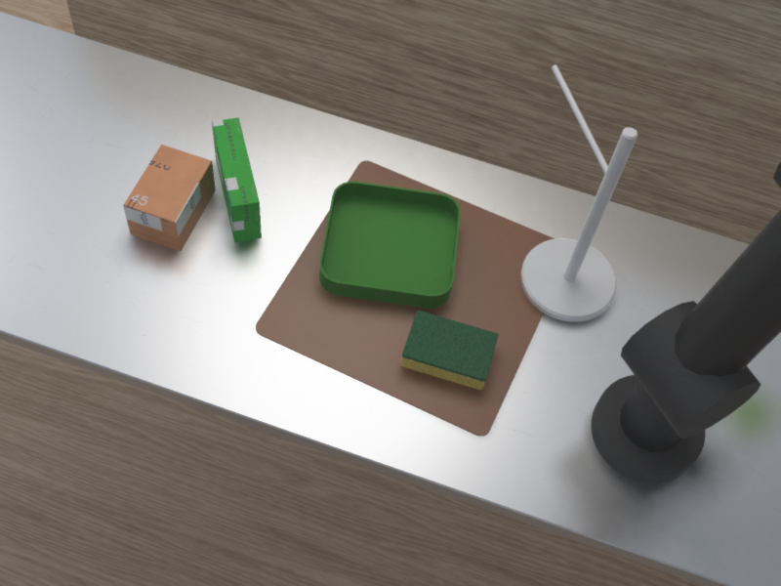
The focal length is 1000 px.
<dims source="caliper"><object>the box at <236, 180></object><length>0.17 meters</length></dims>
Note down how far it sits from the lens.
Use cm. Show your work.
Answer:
Actual size = 17.0 cm (your figure)
Edge pixels: (224, 119), (250, 240)
Size in pixels = √((250 − 224)² + (240 − 119)²) = 124 px
Distance from the camera = focal length × actual size ÷ size in pixels = 1000 × 17.0 ÷ 124 = 137.1 cm
